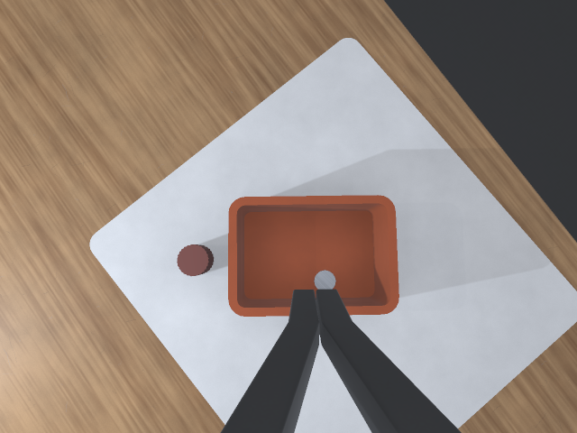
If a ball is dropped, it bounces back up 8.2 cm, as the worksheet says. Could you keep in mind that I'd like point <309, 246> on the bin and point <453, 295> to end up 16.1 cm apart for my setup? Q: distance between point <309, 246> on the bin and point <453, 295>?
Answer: 15.2 cm
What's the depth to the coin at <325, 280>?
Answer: 36.6 cm
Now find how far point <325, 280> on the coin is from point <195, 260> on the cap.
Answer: 12.7 cm
